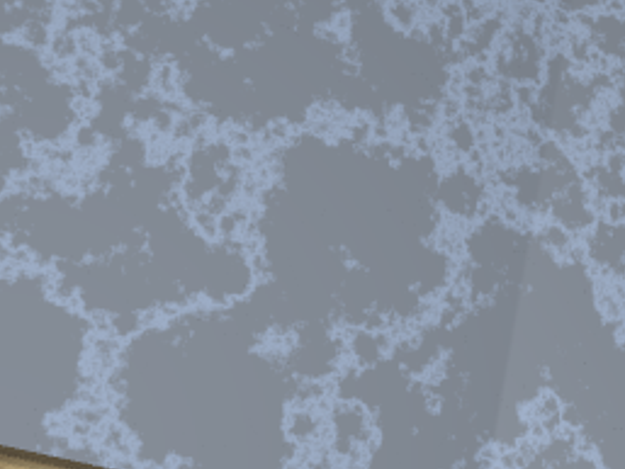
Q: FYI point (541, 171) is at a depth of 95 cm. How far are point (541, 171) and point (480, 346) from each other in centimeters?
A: 20.4 cm
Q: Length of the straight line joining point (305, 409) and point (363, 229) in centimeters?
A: 18.5 cm
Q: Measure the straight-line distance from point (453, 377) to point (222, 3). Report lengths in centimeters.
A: 44.3 cm
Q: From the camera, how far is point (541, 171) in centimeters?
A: 95 cm
